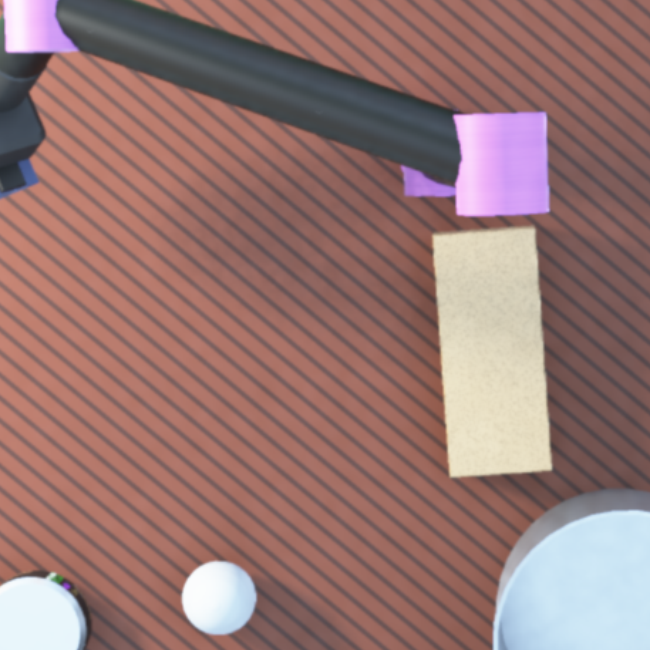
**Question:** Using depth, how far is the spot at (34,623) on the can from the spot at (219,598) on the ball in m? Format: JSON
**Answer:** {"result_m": 0.15}

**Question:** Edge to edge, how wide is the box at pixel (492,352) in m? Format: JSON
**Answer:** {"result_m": 0.08}

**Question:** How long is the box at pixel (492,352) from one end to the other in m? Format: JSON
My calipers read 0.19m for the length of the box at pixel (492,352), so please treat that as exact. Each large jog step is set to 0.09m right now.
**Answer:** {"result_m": 0.19}

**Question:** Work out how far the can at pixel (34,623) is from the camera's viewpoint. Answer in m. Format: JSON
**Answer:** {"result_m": 1.72}

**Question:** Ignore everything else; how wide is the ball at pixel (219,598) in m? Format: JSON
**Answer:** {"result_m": 0.05}

